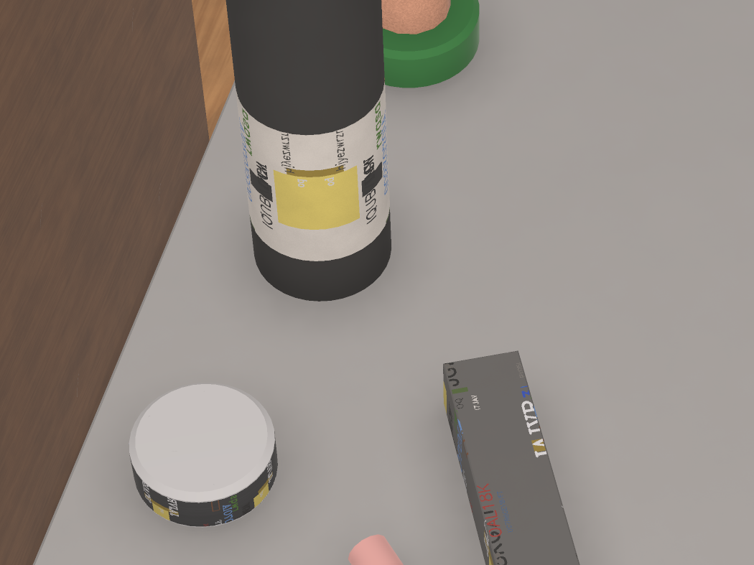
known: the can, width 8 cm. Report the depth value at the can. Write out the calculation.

True size = 8.0 cm (given)
Edges: (131, 462), (276, 446)
Size in pixels = sqrt((276 - 131)^2 + (462 - 446)^2) = 146 px
Focal length: about 2400 px
Depth = focal length * true size / size in pixels = 2400 * 8.0 / 146 = 131.5 cm
